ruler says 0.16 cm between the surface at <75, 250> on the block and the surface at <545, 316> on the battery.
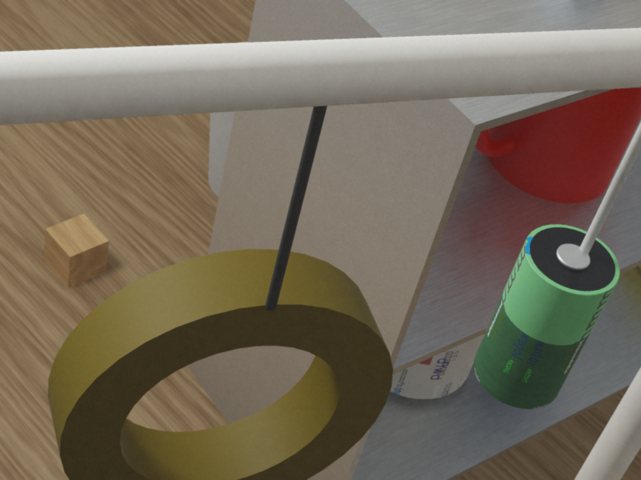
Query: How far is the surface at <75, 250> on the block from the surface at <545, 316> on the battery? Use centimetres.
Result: It looks closer to 48.6 cm, so I'd double-check that 0.16 cm.
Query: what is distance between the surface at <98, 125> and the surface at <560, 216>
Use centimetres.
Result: 40.8 cm.
